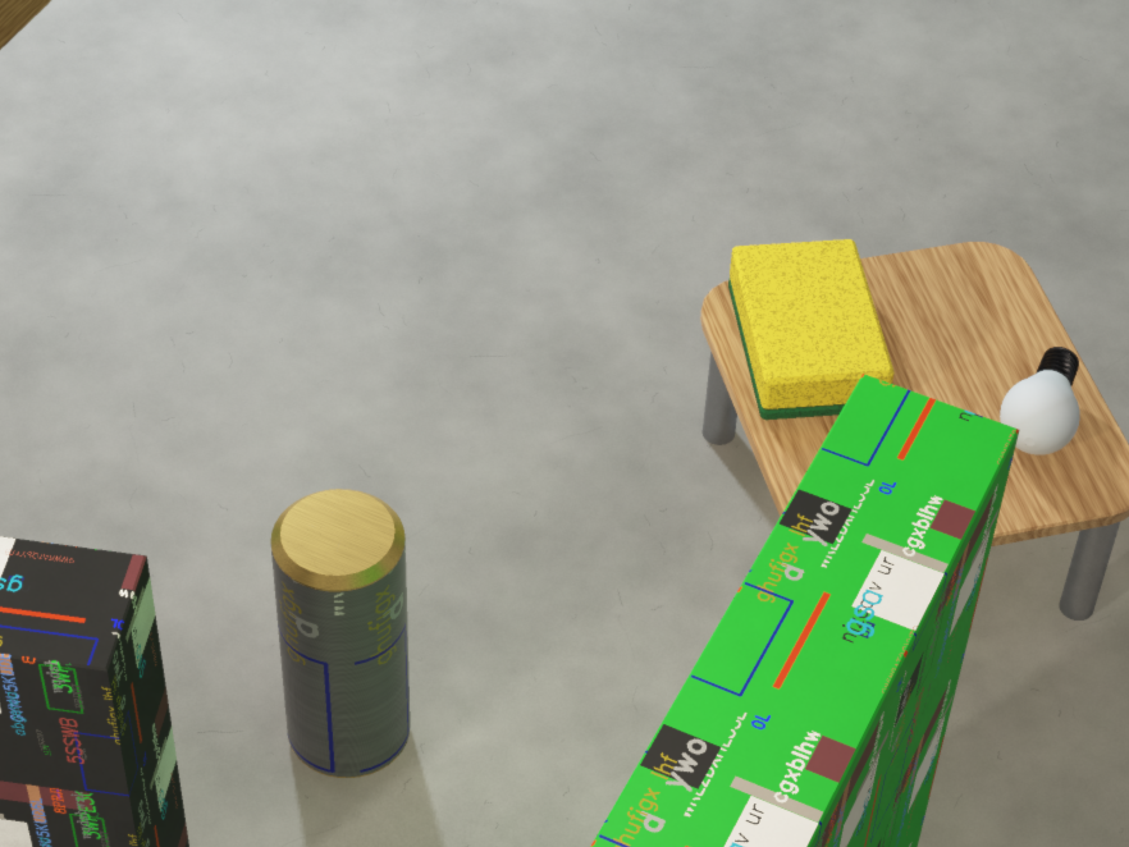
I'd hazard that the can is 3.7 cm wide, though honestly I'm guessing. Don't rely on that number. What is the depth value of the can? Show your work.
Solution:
Real size ~ 5.2 cm
Opposite edges: (280, 635), (408, 631)
Apparent size = sqrt((408 - 280)**2 + (635 - 631)**2) = 128 px
Focal length ~ 2470 px
Depth = focal length * real size / apparent size = 2470 * 5.2 / 128 = 100.3 cm
